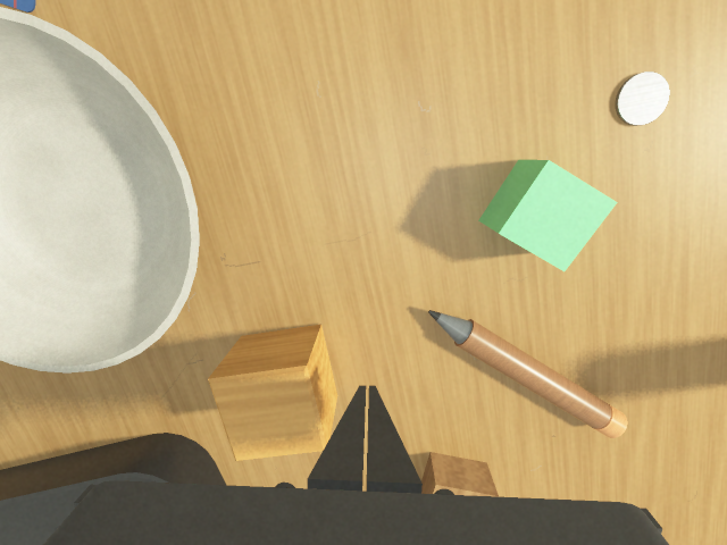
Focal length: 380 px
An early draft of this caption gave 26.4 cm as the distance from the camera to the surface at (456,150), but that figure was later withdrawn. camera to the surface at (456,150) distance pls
15.2 cm
